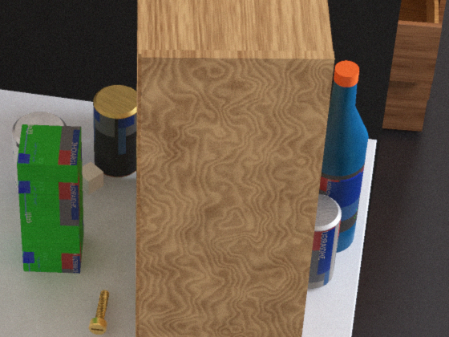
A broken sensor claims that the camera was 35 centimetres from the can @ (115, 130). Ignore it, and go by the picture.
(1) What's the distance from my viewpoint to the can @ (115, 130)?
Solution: 235 centimetres
